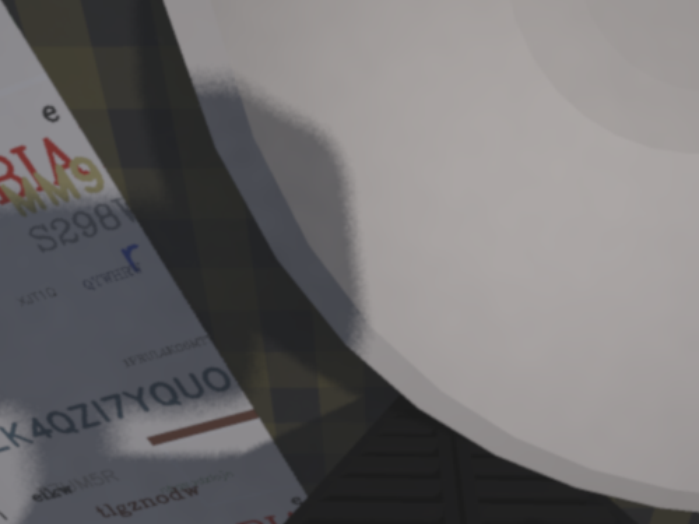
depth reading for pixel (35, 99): 9 cm
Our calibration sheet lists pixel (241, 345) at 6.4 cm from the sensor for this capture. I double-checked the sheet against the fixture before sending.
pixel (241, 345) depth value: 6.4 cm
